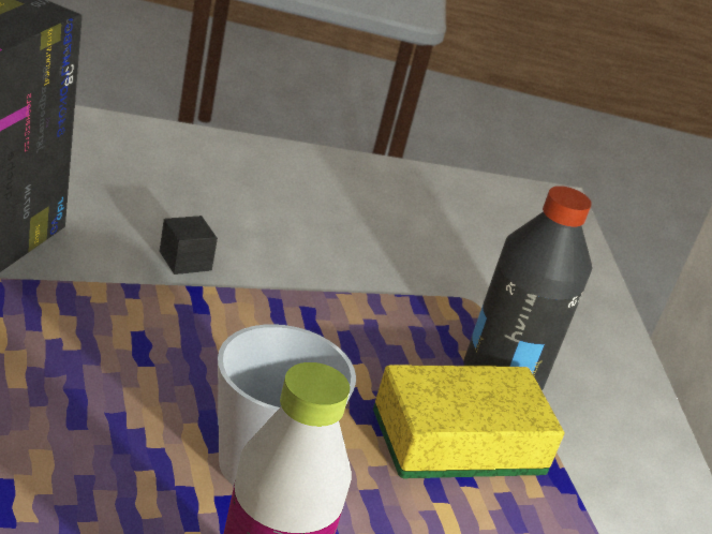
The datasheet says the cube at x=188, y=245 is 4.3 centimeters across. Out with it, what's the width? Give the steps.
Real size = 4.3 cm (as stated)
There's nothing to calculate: the width is 4.3 cm.
